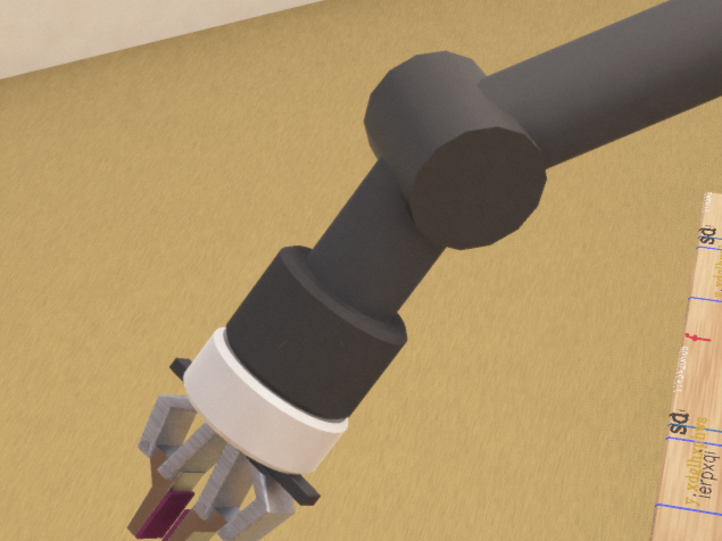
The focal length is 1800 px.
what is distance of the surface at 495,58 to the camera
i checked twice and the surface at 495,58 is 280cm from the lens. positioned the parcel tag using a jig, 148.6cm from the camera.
Seen from the camera, the surface at 495,58 lies at a depth of 280cm.

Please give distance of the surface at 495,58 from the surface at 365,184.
In the real scene, the surface at 495,58 and the surface at 365,184 are separated by 220.4cm, point to point.

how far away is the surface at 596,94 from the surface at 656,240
The surface at 656,240 and the surface at 596,94 are 182.4cm apart.

